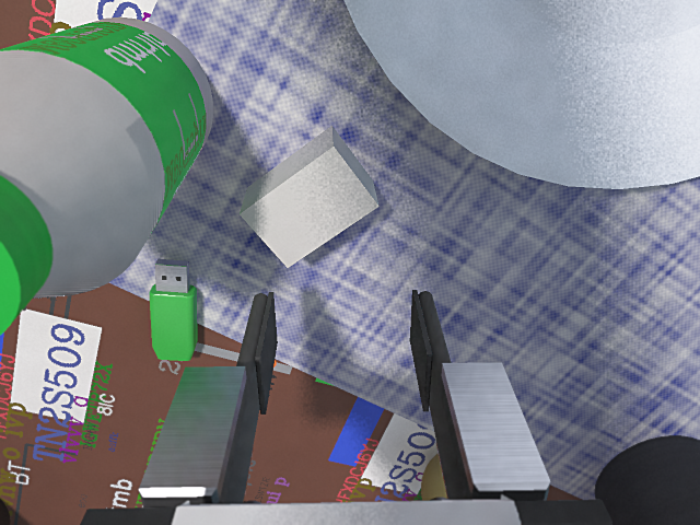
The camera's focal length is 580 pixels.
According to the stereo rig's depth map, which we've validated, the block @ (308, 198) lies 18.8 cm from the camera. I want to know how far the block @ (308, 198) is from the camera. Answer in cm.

The stated value is 18.8 cm.

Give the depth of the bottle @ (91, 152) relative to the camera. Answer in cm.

Depth: 11.1 cm.

